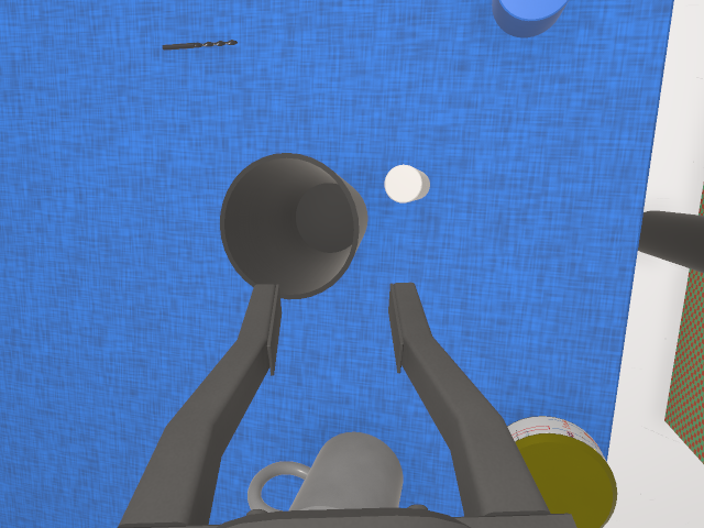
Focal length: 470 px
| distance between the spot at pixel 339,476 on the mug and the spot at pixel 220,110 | 29.2 cm |
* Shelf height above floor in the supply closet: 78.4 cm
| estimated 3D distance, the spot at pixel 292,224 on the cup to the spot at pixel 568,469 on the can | 26.4 cm |
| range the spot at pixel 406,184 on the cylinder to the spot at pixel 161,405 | 31.4 cm |
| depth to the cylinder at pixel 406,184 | 27.2 cm |
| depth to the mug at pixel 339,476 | 33.3 cm |
